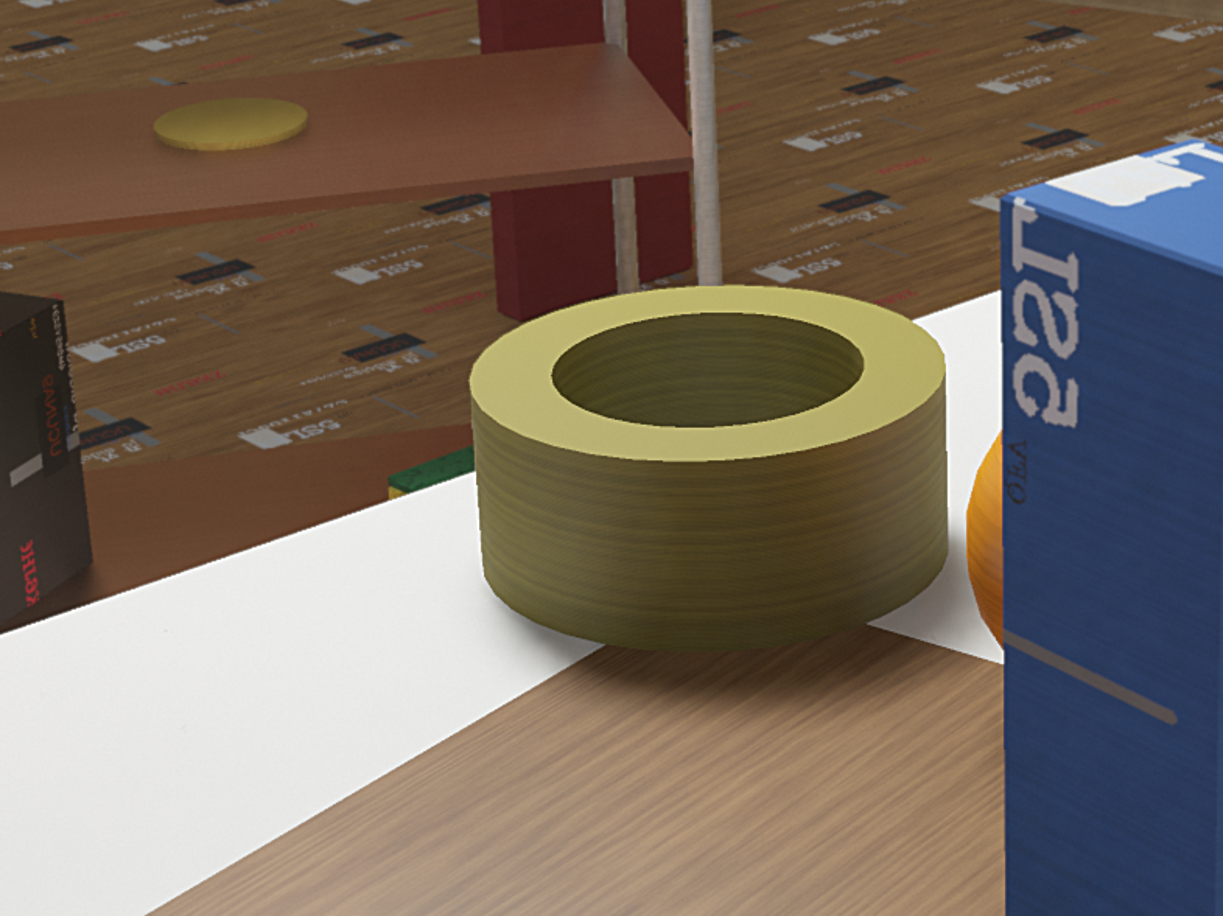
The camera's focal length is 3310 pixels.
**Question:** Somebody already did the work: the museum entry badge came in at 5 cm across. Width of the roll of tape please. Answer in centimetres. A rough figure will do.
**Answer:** Approx. 11 cm

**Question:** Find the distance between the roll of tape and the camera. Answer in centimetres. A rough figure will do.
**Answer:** Approx. 75 cm

